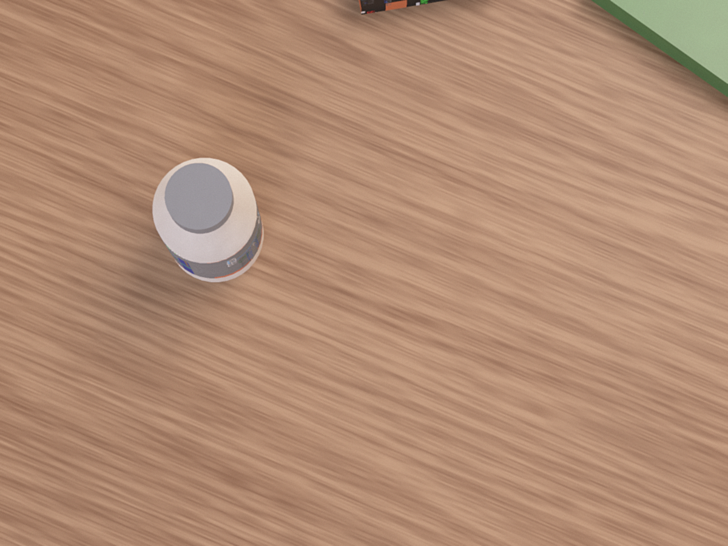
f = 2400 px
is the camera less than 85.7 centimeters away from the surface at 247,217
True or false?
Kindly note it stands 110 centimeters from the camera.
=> false
